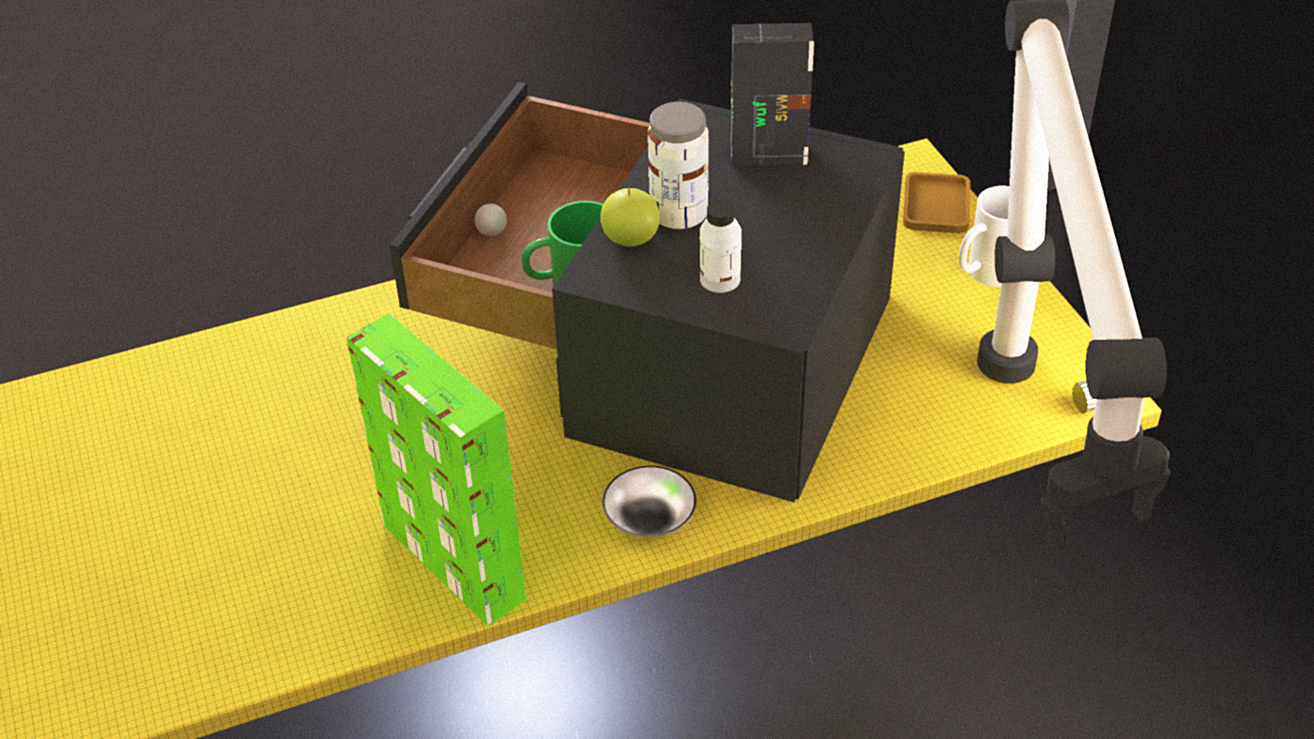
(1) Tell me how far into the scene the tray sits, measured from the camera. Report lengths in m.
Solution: roughly 2.35 meters
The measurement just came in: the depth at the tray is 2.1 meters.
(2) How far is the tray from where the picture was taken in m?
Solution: 2.1 meters
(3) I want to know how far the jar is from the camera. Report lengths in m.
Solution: roughly 1.68 meters
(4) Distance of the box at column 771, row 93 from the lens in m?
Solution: roughly 1.75 meters
